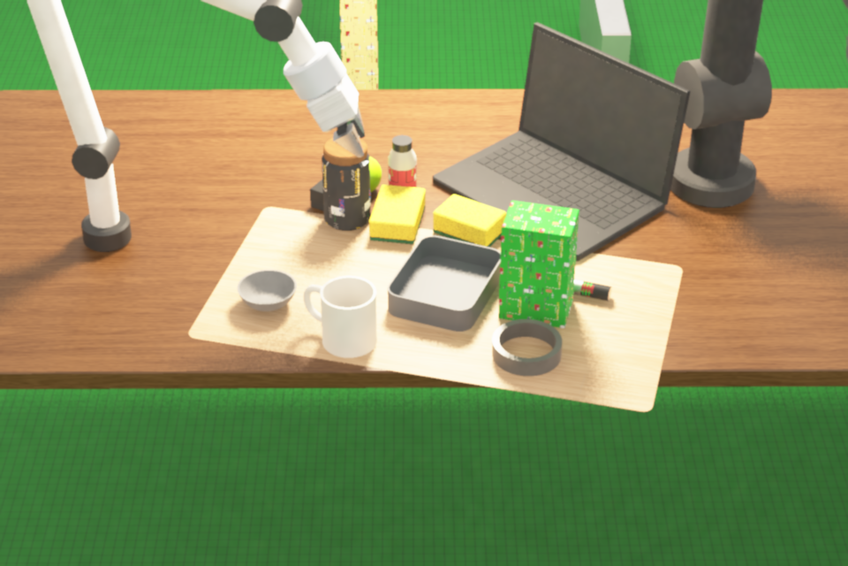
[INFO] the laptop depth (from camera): 2.5 m
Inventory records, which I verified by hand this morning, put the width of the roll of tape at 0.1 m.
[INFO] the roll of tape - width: 0.1 m
